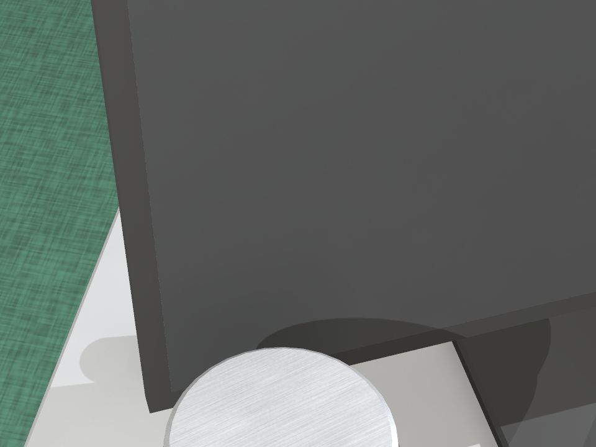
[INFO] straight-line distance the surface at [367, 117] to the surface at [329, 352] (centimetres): 12.3
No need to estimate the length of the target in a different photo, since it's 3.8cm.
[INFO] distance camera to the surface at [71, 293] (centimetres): 189.4
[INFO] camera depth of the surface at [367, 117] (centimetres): 47
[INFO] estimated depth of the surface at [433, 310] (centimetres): 56
